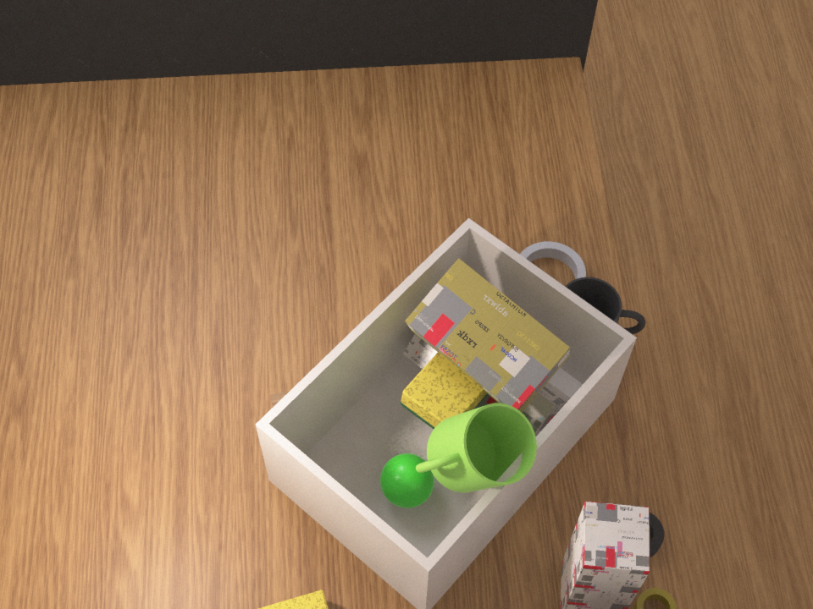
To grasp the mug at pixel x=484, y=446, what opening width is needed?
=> 0.09 m.
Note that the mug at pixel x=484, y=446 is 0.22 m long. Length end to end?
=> 0.22 m.
